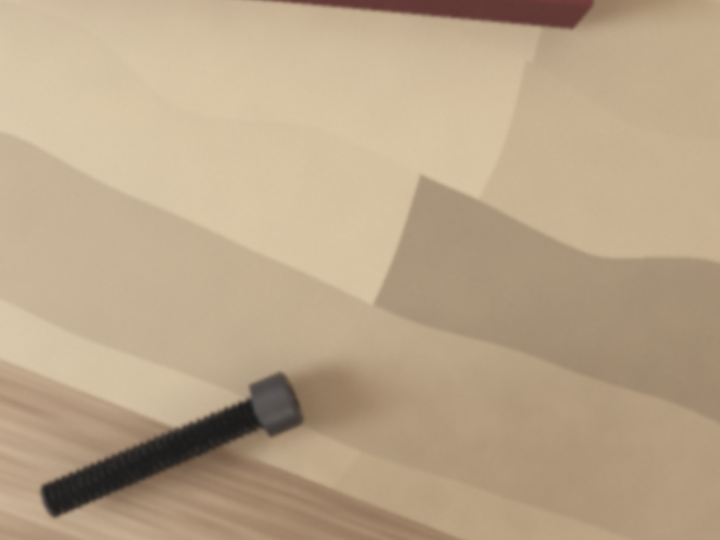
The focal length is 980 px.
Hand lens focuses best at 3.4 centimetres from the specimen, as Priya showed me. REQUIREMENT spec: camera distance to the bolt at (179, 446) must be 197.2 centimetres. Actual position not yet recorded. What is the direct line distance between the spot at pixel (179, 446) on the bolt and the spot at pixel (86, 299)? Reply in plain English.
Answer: They're about 2.9 centimetres apart.
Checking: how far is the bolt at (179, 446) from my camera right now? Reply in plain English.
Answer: 15.4 centimetres.
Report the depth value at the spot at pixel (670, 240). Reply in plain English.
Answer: Close to 16.3 centimetres.
